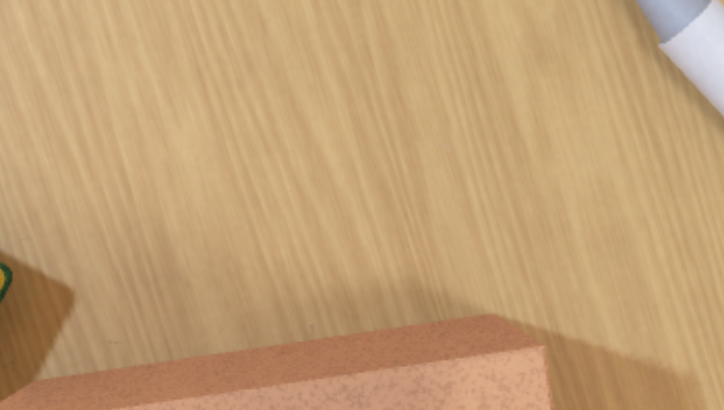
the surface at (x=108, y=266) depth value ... 27cm.
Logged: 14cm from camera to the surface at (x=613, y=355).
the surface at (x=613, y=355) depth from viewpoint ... 14cm.
